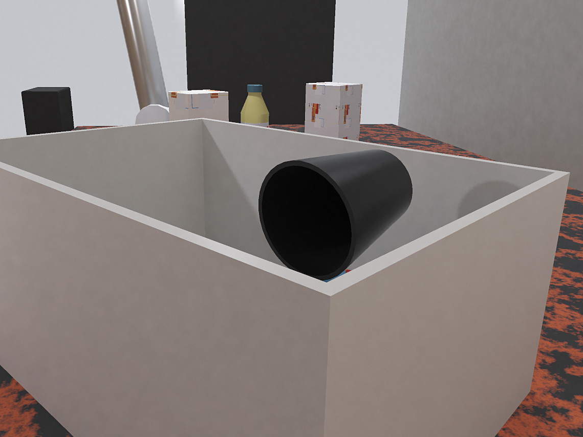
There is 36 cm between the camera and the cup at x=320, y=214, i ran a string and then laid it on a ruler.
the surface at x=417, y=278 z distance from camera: 21.4 cm
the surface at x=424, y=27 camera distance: 487.1 cm
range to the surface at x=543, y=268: 35.7 cm
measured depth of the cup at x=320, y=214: 36 cm
